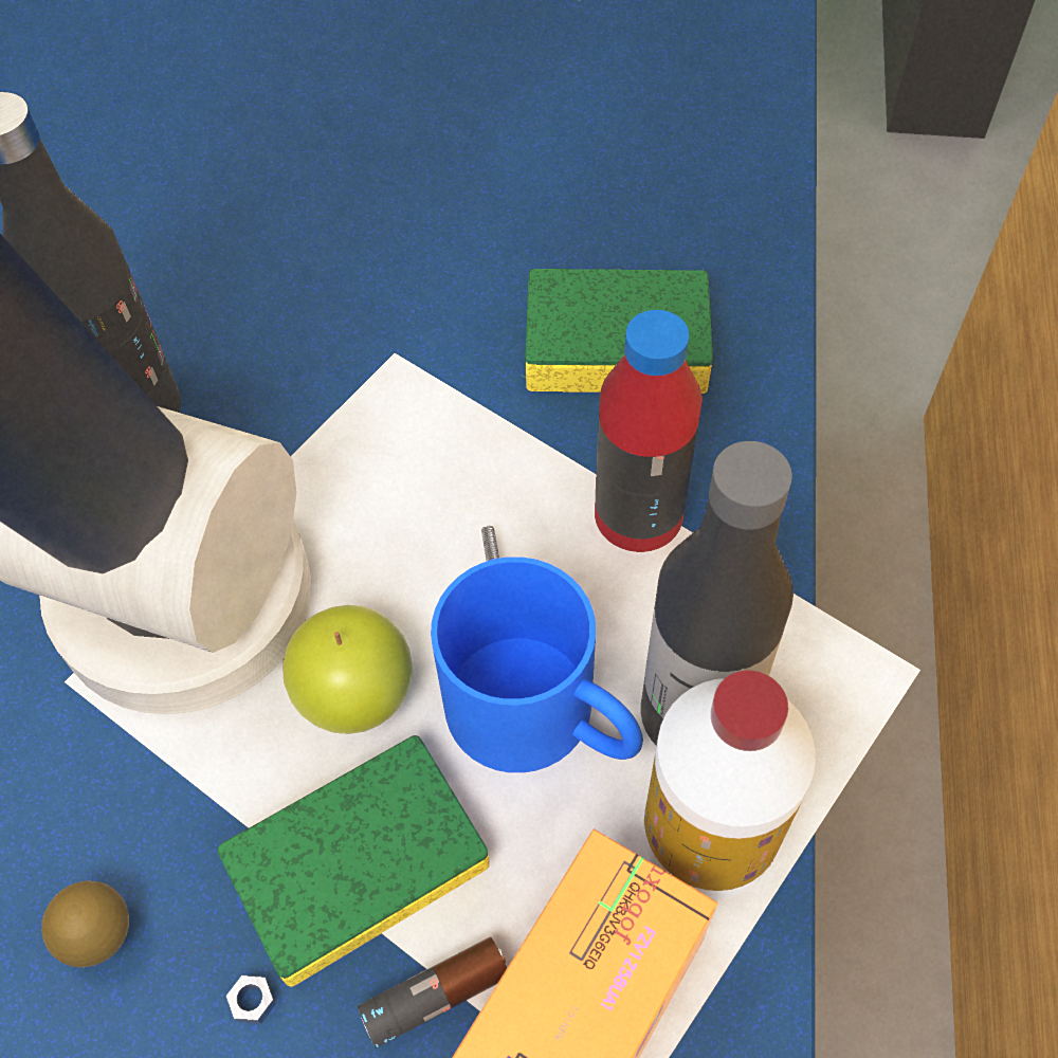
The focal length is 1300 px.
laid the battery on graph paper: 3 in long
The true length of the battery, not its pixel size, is 3 in.
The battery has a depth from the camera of 26 in.
